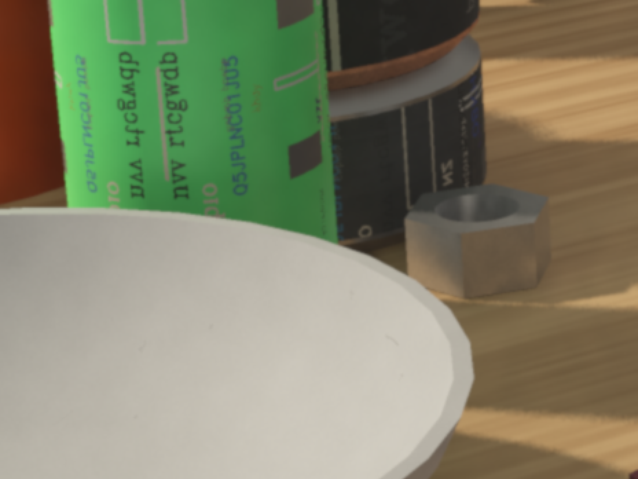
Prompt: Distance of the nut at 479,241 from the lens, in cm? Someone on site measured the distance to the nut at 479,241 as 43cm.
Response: 43cm

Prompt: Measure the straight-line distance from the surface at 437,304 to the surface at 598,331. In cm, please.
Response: 7cm

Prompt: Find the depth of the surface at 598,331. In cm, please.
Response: 42cm

